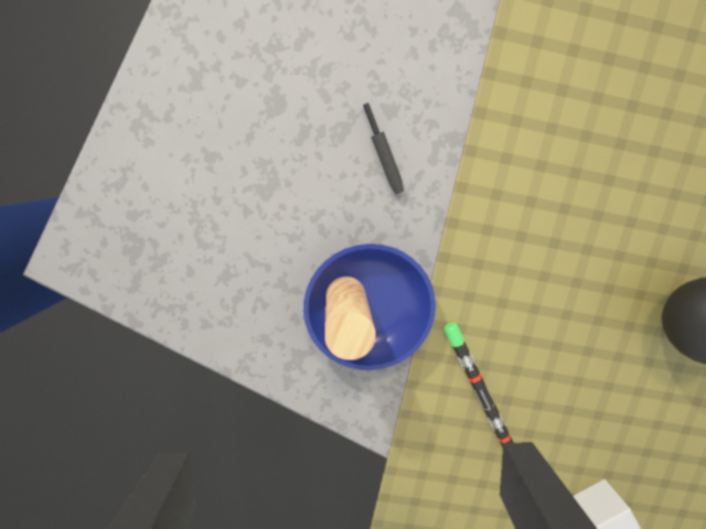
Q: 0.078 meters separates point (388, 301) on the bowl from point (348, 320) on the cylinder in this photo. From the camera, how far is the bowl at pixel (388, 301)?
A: 0.297 meters
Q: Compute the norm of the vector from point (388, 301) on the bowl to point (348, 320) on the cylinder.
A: 0.078 meters
